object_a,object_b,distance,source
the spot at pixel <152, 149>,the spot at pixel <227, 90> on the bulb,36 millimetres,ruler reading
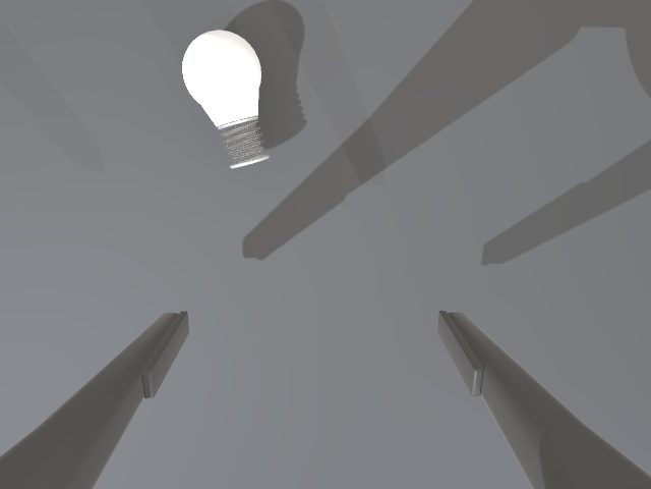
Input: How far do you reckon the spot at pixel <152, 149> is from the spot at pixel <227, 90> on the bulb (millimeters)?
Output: 36
